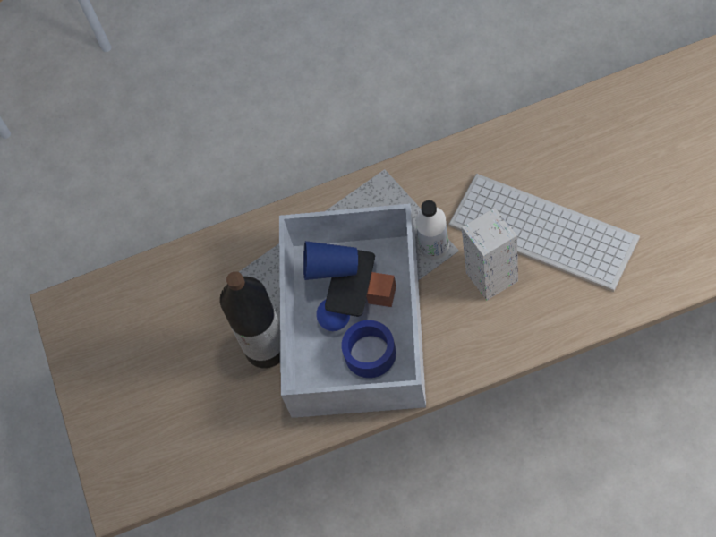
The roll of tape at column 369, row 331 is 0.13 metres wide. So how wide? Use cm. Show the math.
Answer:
True size ≈ 13.0 cm (from the question)
Answer: 13.0 cm
